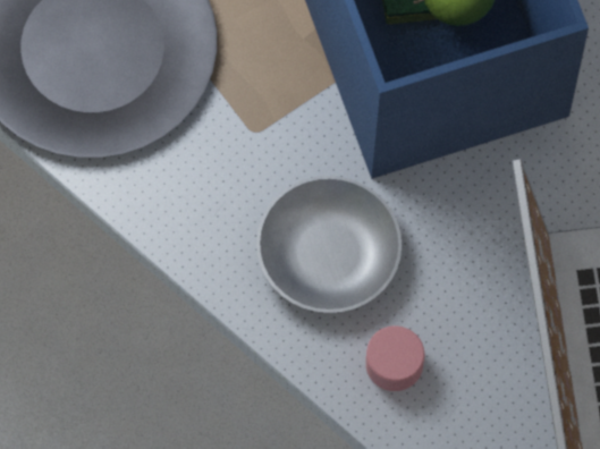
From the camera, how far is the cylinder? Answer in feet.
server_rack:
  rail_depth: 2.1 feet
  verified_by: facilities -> Roughly 12 feet
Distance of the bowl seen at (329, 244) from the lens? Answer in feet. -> Roughly 12 feet
